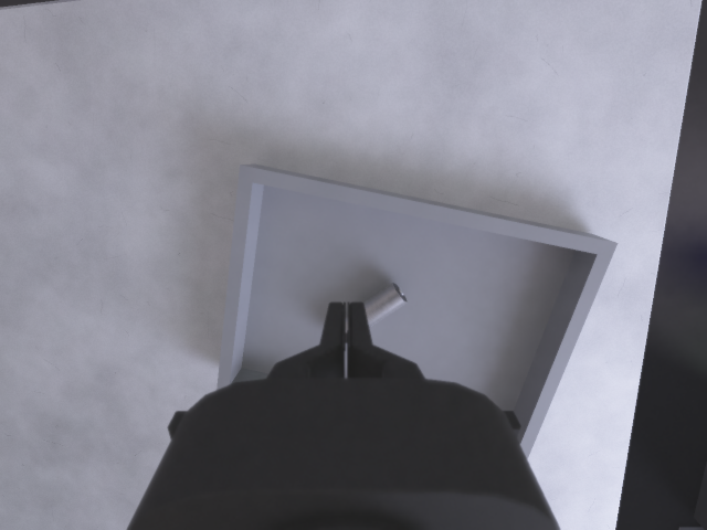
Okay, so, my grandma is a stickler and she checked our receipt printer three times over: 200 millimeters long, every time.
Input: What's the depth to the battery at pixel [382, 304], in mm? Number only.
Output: 211
